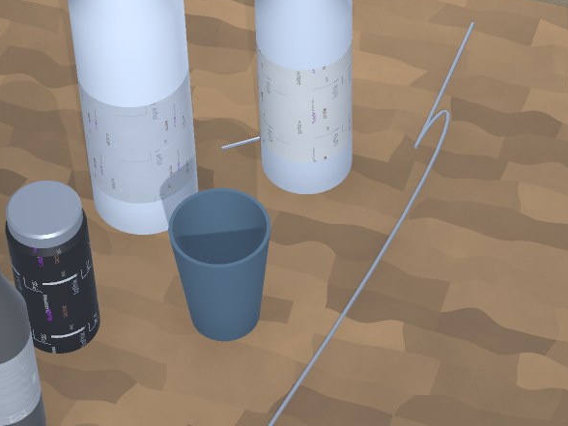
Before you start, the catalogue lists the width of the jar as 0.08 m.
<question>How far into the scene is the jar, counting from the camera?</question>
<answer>around 2.16 m</answer>
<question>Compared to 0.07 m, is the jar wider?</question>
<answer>yes</answer>
